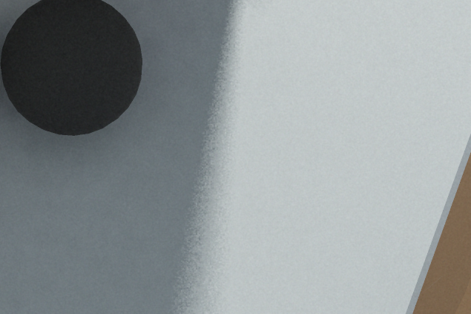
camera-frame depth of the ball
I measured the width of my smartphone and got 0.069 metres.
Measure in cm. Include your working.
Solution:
Actual span ≈ 3.9 cm
Edge pixels: (21, 114), (121, 14)
Apparent span = √((121 - 21)² + (114 - 14)²) = 141 px
Focal length ≈ 1750 px
Distance from the camera = focal length · actual span / apparent span = 1750 · 3.9 / 141 = 48.4 cm
